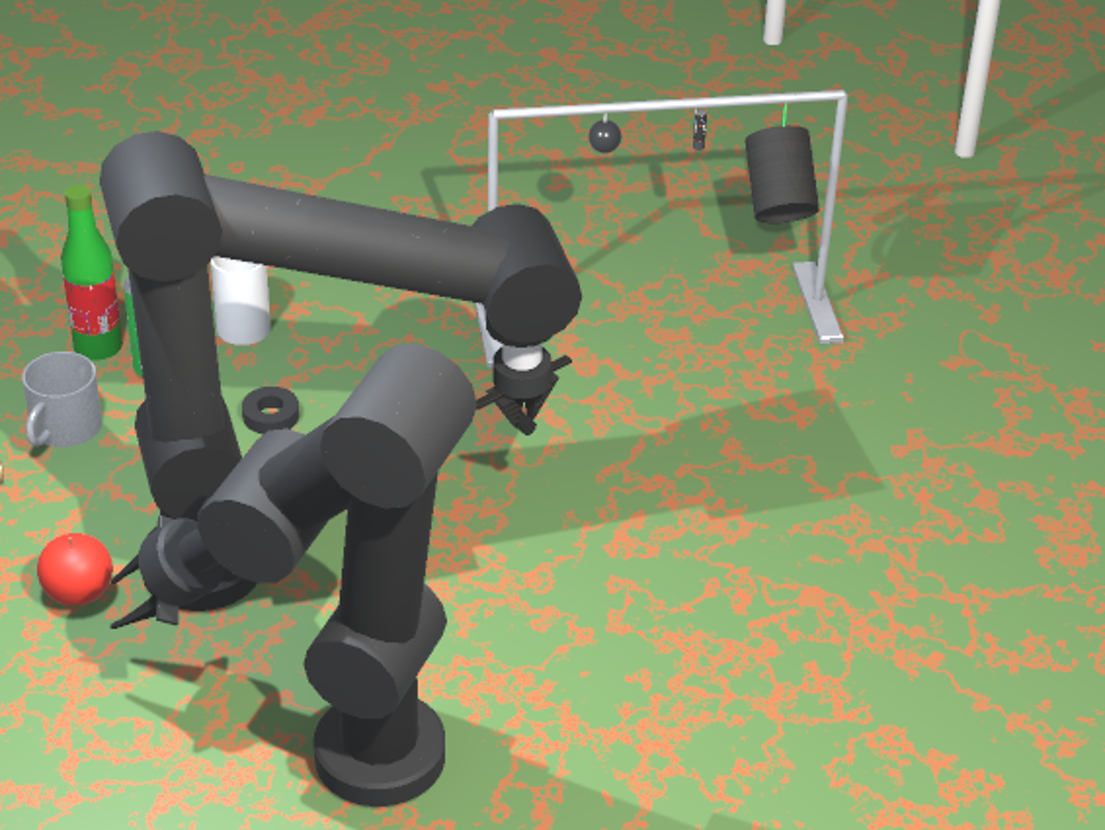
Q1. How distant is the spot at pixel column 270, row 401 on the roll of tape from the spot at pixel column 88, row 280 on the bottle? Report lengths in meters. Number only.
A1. 0.26

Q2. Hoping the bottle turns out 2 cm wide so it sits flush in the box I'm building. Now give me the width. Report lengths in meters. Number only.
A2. 0.06

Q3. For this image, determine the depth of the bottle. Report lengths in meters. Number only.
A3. 2.83

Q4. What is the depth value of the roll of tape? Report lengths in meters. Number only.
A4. 2.85

